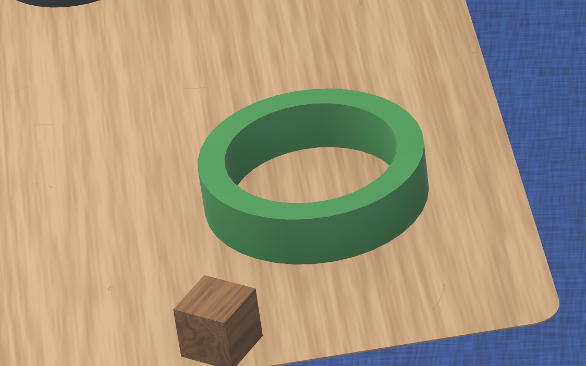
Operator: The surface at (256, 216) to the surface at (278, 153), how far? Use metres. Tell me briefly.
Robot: Roughly 0.08 m.
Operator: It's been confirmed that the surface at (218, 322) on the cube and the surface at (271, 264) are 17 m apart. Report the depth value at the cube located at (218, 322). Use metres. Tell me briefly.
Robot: The depth is 1.24 m.
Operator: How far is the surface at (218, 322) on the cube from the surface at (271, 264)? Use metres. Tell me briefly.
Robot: That 17 m doesn't fit this picture. I'd estimate 0.08 m.
